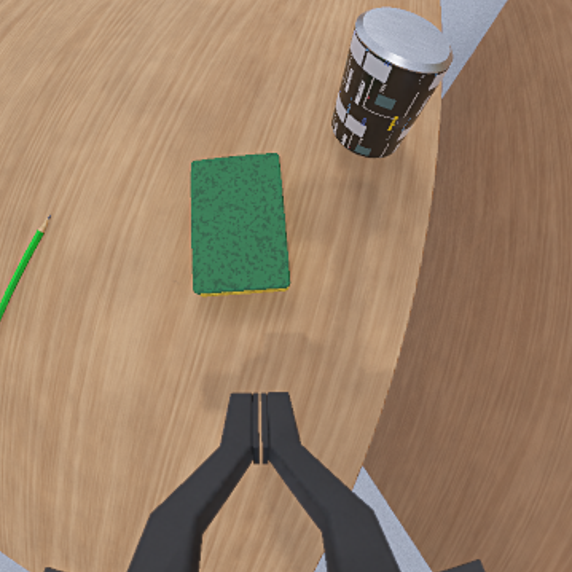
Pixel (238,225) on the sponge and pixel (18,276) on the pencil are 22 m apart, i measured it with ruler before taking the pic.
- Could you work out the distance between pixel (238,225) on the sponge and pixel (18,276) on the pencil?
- It looks closer to 22.1 cm, so I'd double-check that 22 m.
